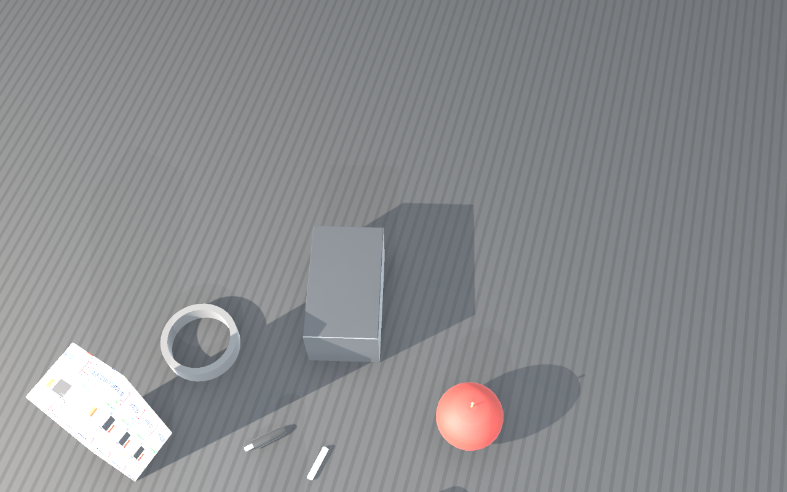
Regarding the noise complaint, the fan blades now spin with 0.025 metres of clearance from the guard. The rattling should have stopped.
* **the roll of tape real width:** 0.091 metres
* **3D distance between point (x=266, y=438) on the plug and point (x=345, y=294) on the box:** 0.189 metres
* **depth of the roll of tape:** 1.035 metres
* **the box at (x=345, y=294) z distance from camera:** 0.98 metres
